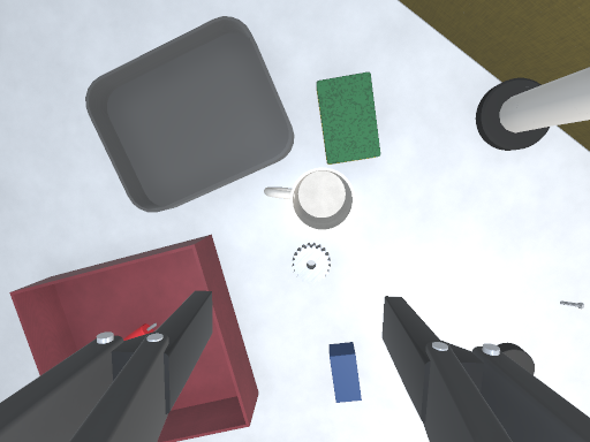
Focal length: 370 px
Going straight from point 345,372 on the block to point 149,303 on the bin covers 30.4 centimetres.
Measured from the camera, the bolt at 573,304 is 51.4 centimetres away.
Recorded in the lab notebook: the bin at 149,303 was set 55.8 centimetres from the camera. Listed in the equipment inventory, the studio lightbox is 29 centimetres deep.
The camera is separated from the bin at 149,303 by 55.8 centimetres.
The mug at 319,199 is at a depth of 52 centimetres.
